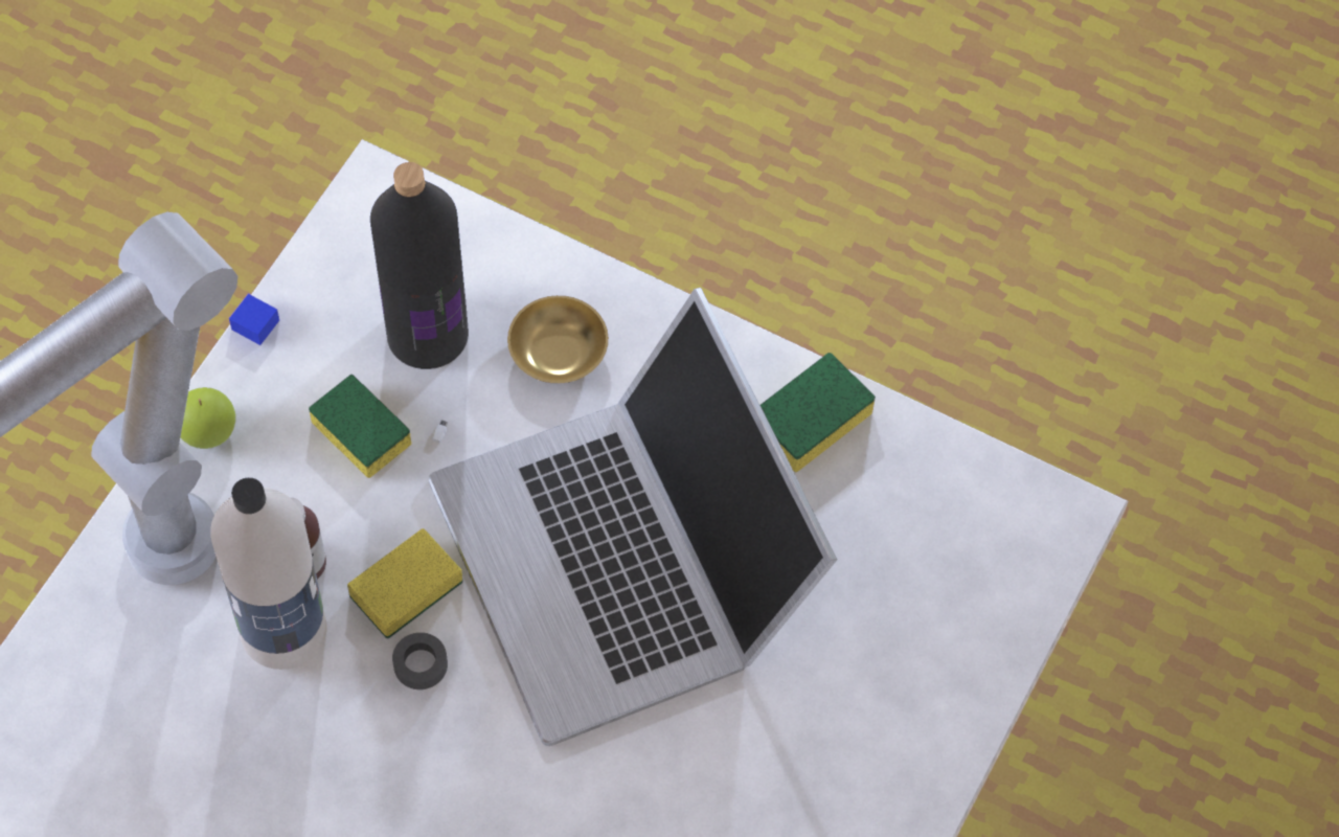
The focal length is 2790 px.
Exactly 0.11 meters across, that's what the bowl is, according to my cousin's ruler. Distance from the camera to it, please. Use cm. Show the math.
Real size ≈ 11.0 cm (given)
Endpoints: (507, 339), (608, 339)
Size in the image = 608 - 507 = 101 px
Distance from the camera = focal length · real size / size in the image = 2790 · 11.0 / 101 = 303.9 cm
